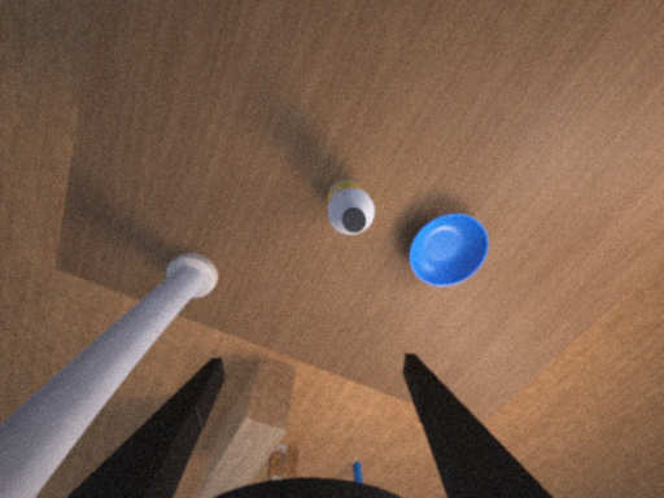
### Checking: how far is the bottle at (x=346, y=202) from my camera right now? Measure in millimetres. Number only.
329

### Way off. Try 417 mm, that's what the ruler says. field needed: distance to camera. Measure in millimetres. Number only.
417

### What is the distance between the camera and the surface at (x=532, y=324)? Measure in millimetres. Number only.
720

